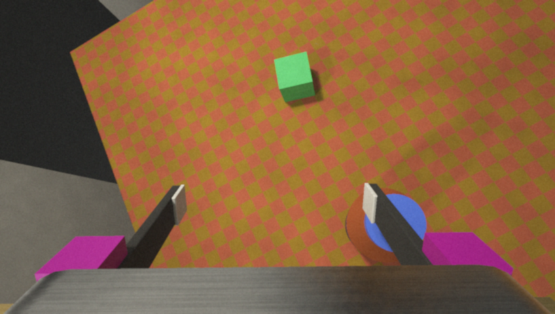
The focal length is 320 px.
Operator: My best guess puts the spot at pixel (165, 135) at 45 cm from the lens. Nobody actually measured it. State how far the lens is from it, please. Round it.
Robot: 38 cm
